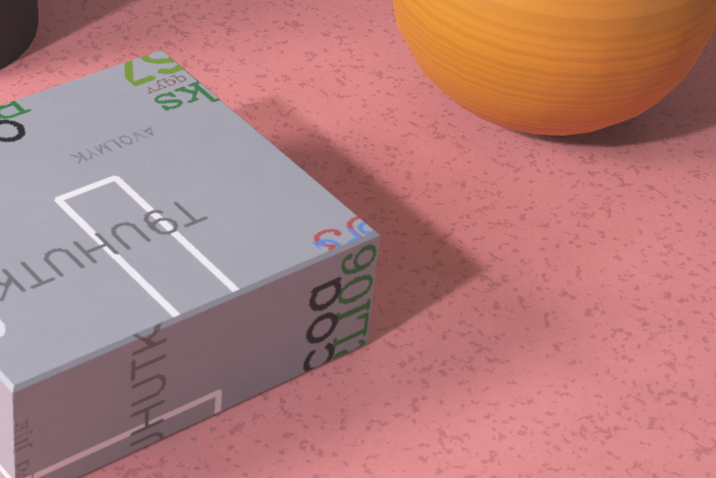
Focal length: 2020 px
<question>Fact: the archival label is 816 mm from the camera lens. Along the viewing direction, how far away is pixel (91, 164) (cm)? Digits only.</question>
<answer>40.6</answer>
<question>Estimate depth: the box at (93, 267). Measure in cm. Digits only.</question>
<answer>38.1</answer>
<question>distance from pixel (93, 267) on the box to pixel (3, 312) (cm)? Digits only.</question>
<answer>2.1</answer>
